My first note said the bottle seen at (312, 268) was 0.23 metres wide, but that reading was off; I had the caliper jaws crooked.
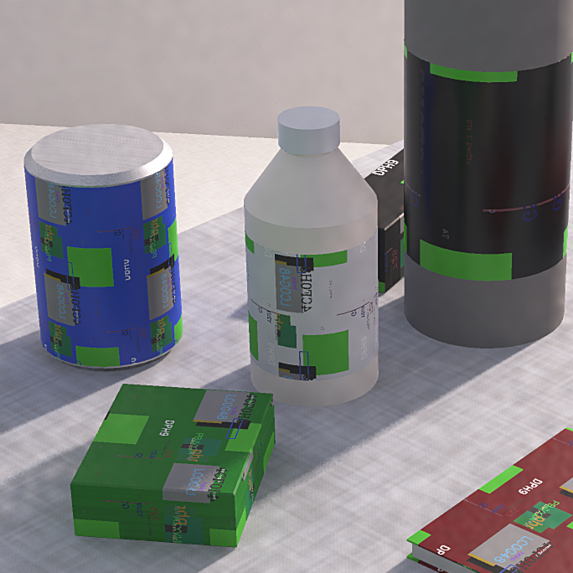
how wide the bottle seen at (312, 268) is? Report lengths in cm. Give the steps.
Distance ≈ 97.9 cm
Edge pixels: (246, 258), (377, 254)
Apparent span = sqrt((377 - 246)^2 + (258 - 254)^2) = 131 px
Focal length ≈ 2000 px
Physical span = distance * apparent span / focal length = 97.9 * 131 / 2000 = 6.4 cm
